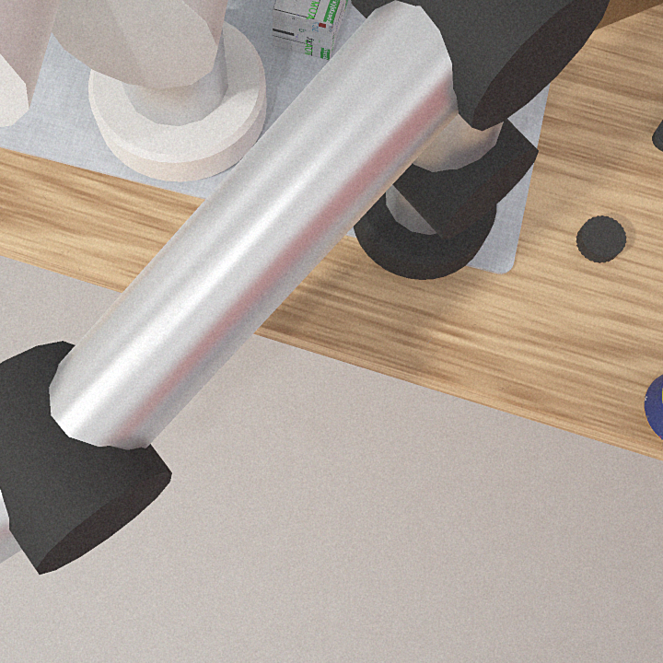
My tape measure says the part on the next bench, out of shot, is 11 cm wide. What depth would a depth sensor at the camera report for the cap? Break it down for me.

Actual size ≈ 3.4 cm
Edges: (584, 255), (617, 223)
Size in the image = sqrt((617 - 584)^2 + (255 - 223)^2) = 46 px
Focal length ≈ 790 px
Depth = focal length * actual size / size in the image = 790 * 3.4 / 46 = 58.4 cm
